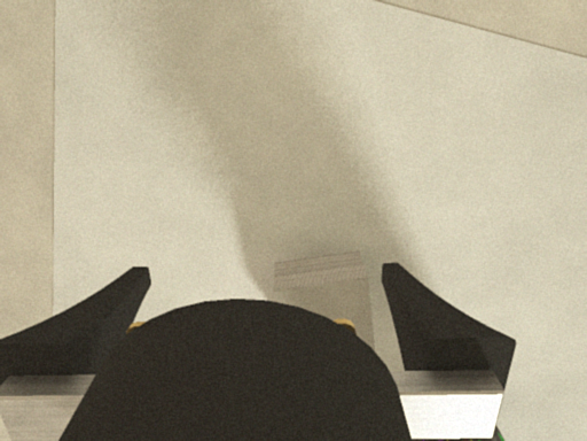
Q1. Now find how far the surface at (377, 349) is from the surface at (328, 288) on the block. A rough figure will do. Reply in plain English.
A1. Straight-line distance, the surface at (328, 288) on the block to the surface at (377, 349): 0.06 meters.

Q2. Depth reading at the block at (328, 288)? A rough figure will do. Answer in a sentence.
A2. In camera coordinates, the block at (328, 288) has a depth of 0.17 meters.

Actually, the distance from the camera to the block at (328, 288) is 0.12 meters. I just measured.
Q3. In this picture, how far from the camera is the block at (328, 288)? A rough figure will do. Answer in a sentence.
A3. The block at (328, 288) is at a depth of 0.12 meters.

